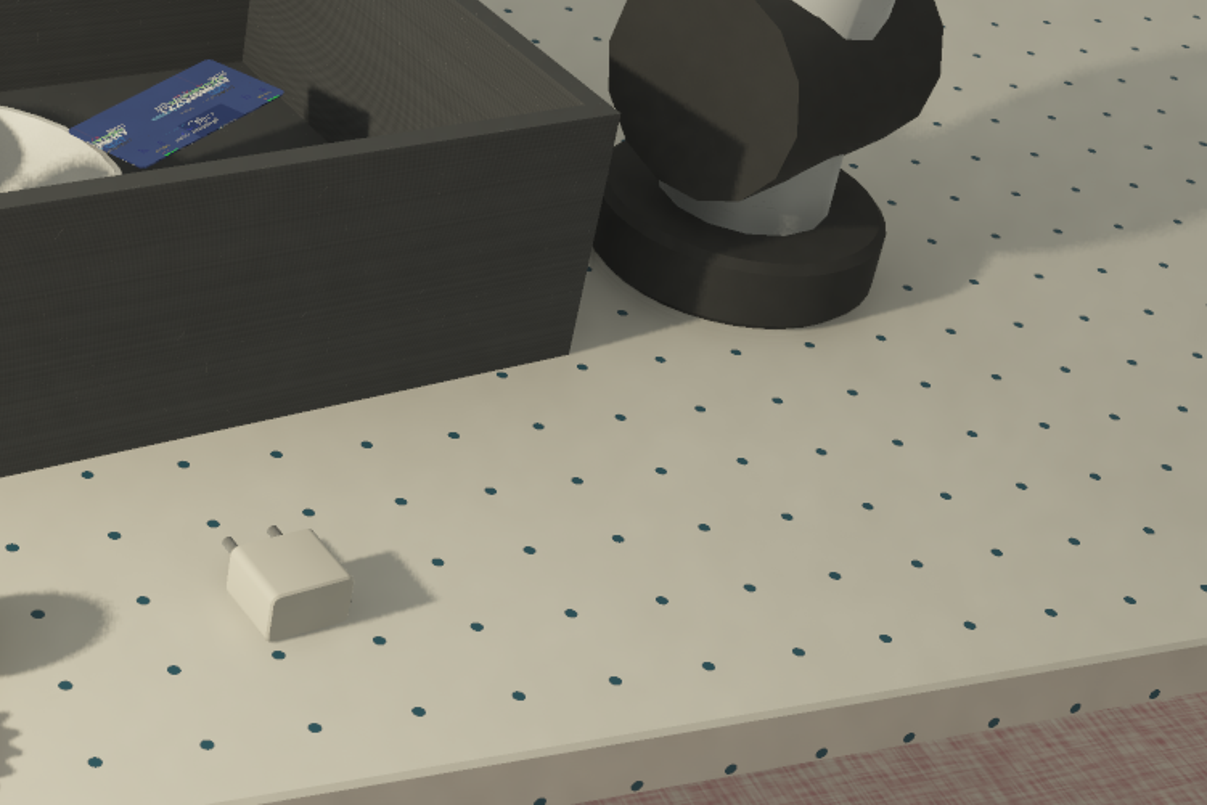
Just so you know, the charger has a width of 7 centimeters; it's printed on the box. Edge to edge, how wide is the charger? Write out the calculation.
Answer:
Physical size = 7.0 cm (given)
So the width is 7.0 cm.
